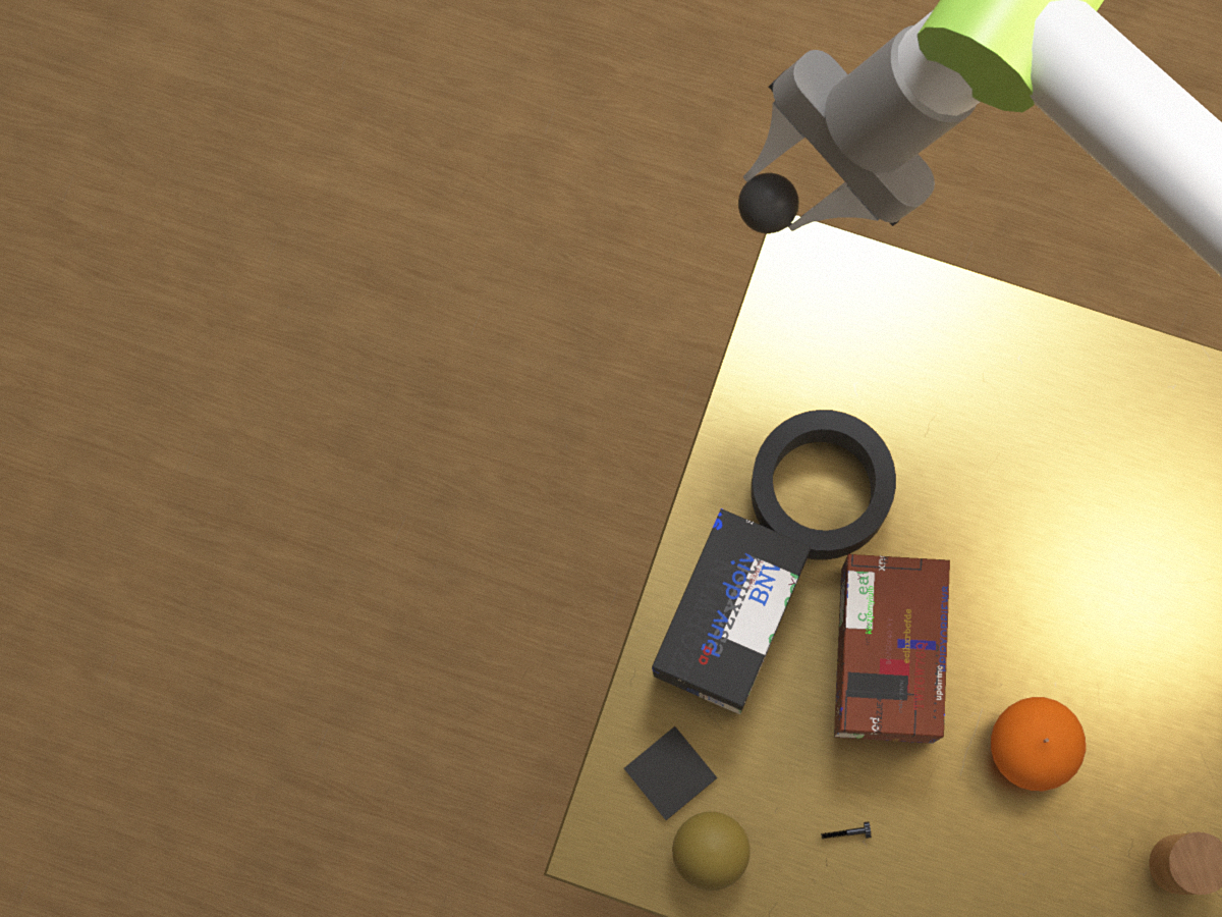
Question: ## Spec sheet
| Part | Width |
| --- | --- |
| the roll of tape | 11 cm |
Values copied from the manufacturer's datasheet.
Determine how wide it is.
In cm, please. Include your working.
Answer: True span ≈ 11.0 cm, as given
No estimate is needed, so the answer is 11.0 cm.
